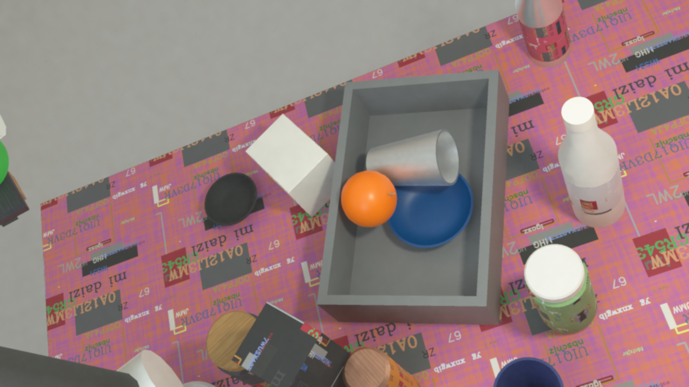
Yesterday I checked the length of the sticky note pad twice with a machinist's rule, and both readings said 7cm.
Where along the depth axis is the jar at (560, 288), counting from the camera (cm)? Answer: 89cm
